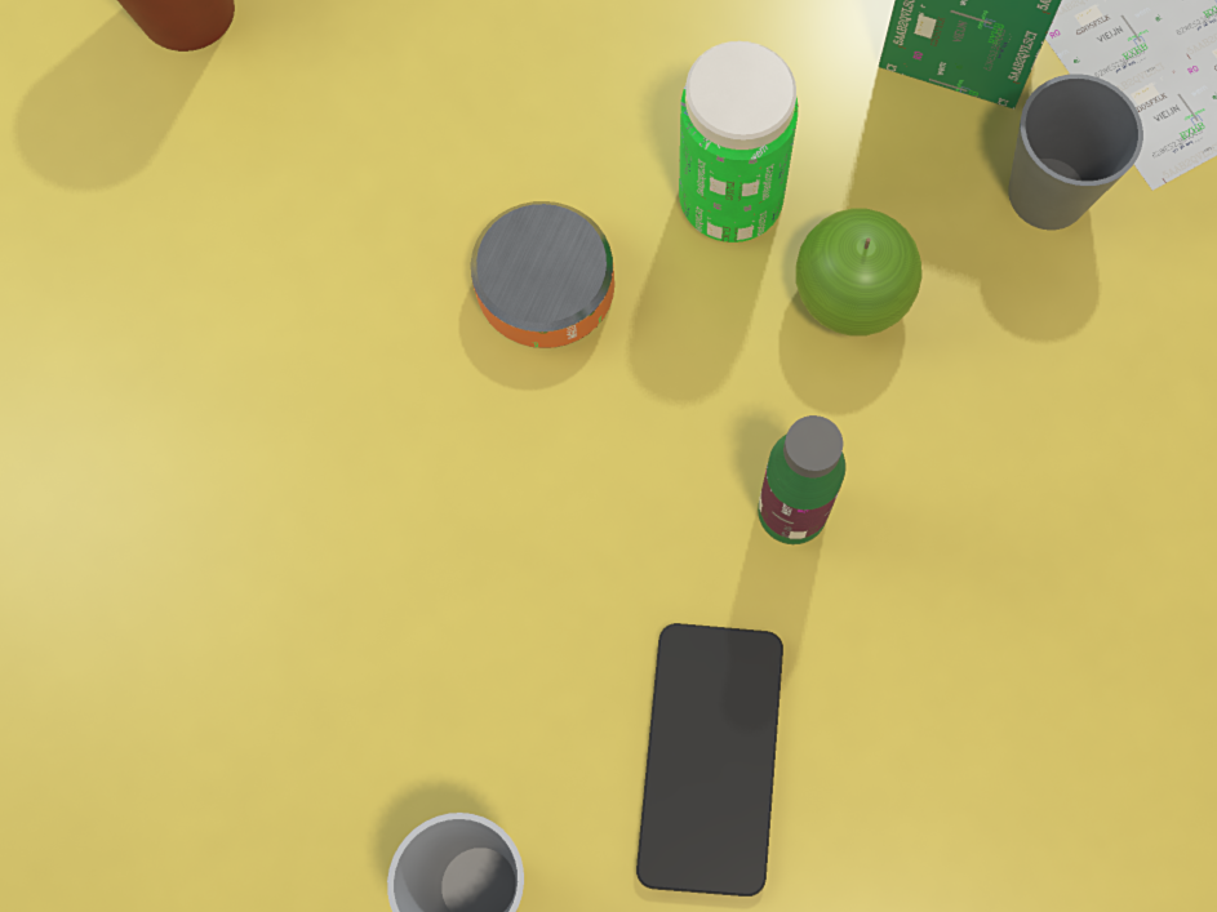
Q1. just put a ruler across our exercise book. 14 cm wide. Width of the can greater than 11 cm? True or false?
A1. False.

